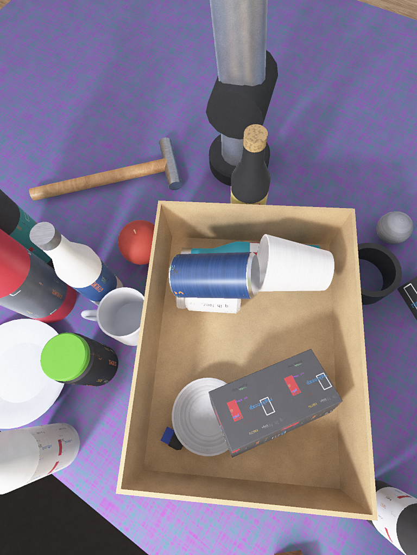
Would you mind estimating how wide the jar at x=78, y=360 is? around 66 millimeters
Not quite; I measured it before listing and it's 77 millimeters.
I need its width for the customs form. 77 millimeters
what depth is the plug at around 596 millimeters
